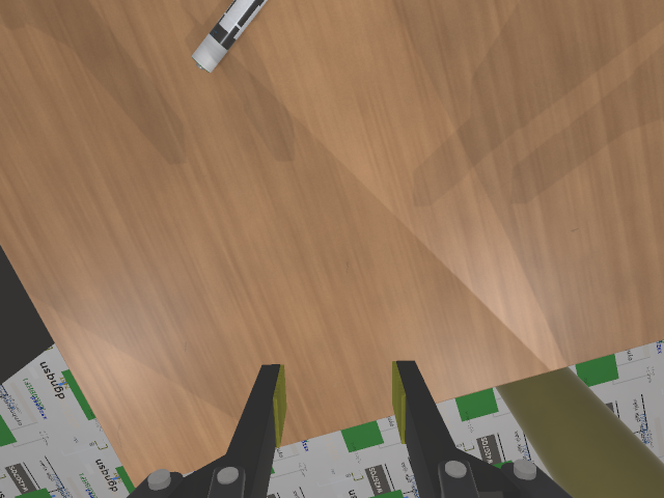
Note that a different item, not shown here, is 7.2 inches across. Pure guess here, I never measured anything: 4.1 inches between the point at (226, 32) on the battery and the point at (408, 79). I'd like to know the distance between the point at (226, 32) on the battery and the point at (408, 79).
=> Between the point at (226, 32) on the battery and the point at (408, 79), the distance is 3.3 inches.
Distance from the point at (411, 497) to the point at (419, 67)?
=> From the point at (419, 67) to the point at (411, 497) it is 43.8 inches.
